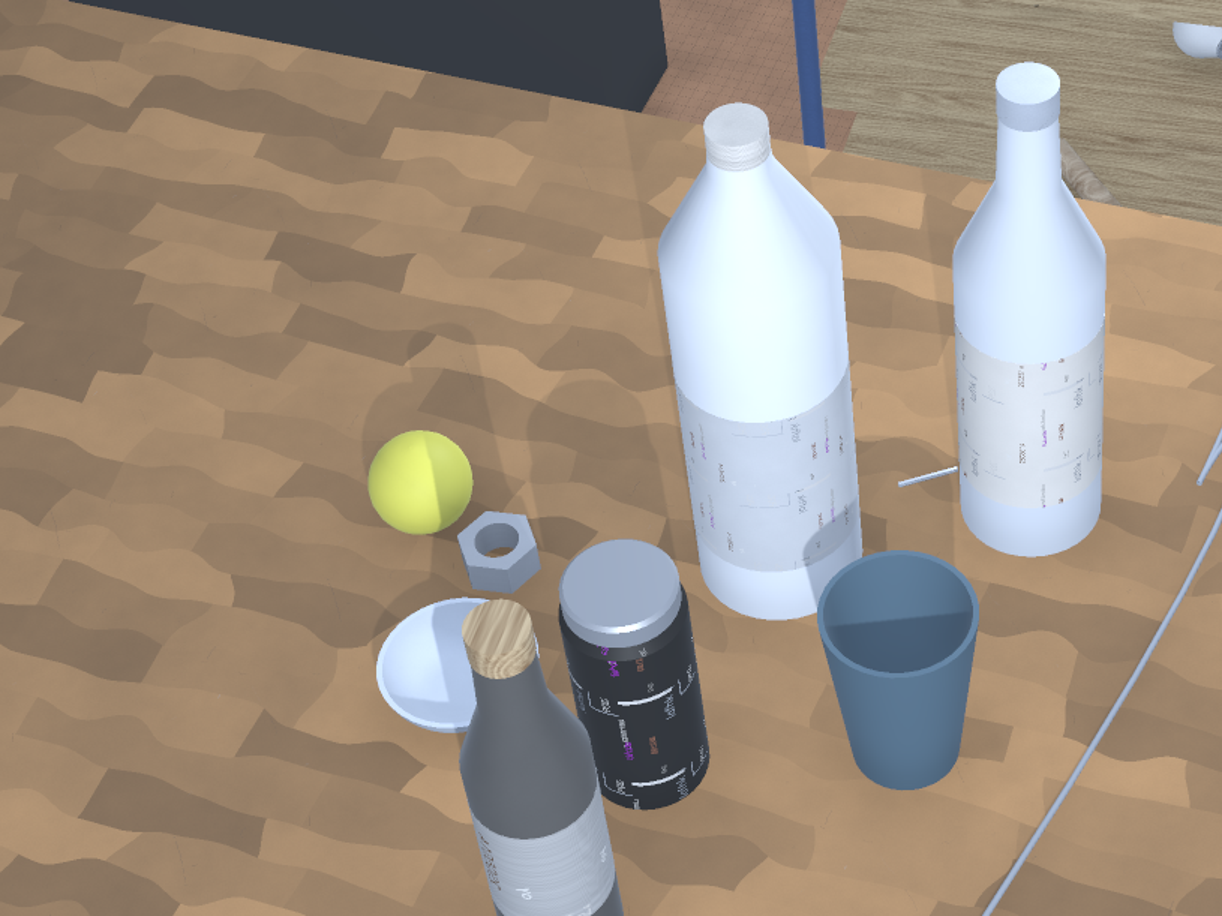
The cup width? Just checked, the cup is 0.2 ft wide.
It's 0.2 ft.

